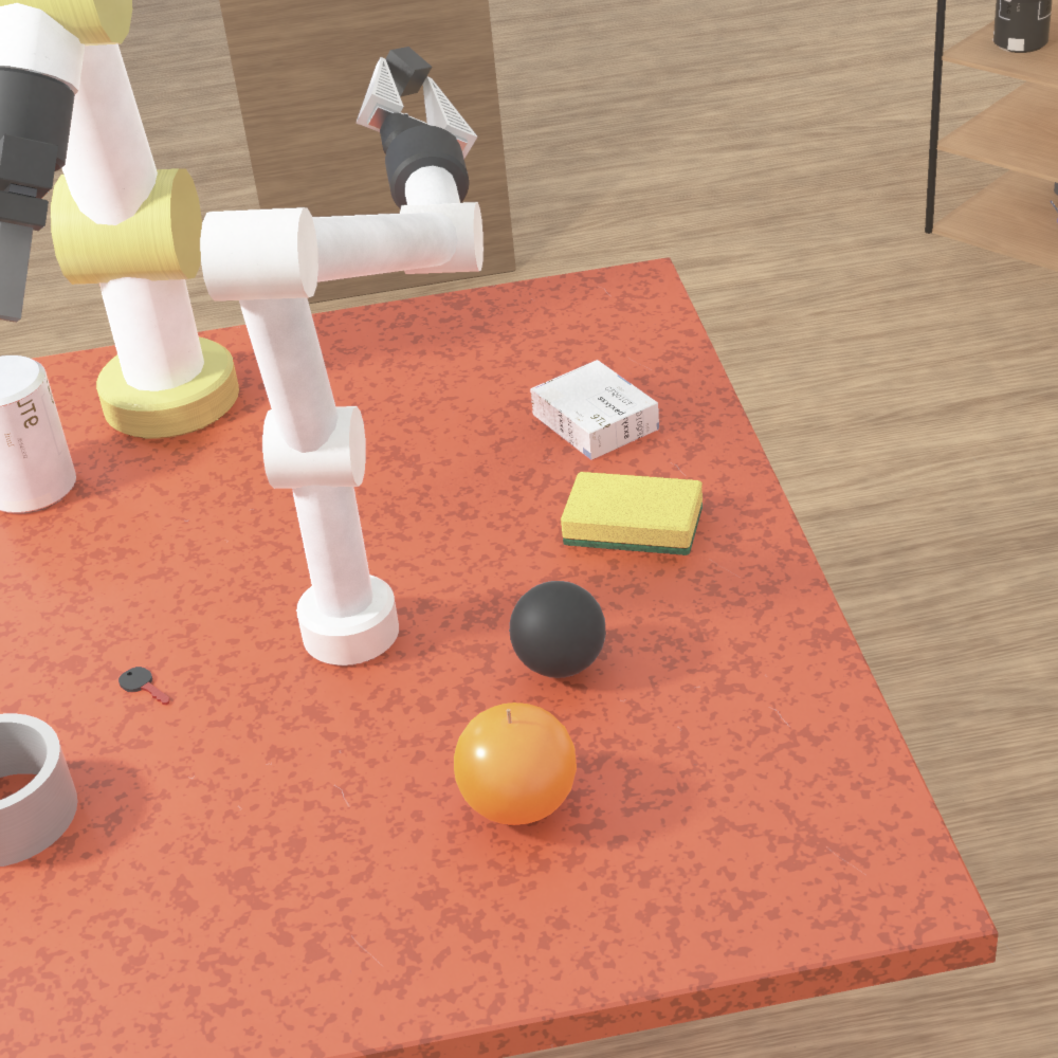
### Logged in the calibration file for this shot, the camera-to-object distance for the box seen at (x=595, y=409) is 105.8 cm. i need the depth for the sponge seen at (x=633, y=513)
~97.6 cm

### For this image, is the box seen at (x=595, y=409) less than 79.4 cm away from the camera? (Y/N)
N

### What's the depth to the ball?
~87.1 cm

